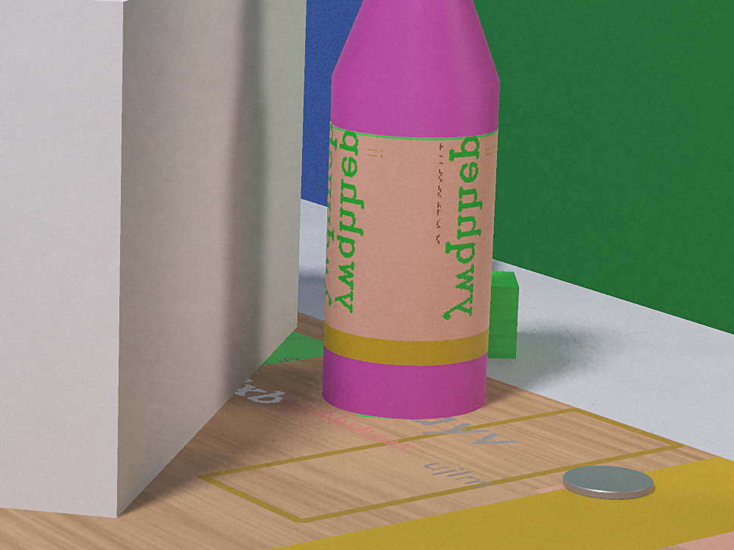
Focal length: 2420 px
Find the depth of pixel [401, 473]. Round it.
Somewhere near 61 cm.
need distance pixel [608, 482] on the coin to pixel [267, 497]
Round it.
Somewhere around 8 cm.
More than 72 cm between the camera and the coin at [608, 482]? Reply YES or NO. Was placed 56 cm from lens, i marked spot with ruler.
NO
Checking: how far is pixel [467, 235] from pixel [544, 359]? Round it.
Straight line: 8 cm.
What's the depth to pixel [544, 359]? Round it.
The depth is 68 cm.
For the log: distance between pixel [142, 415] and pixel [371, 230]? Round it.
Straight line: 9 cm.
